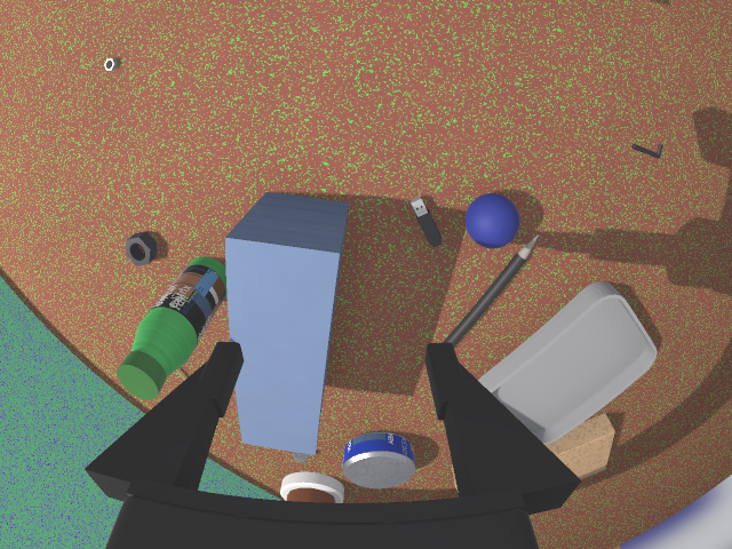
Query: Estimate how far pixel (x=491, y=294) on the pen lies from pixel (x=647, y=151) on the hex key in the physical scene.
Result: Around 18.8 centimeters, point to point.
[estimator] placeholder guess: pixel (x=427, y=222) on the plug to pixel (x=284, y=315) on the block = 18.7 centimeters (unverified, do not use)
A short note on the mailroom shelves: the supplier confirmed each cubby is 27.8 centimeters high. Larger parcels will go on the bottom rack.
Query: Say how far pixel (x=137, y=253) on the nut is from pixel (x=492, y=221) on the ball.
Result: Roughly 29.1 centimeters.
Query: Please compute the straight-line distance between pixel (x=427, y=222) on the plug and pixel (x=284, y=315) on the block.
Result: Looks like 12.2 centimeters.
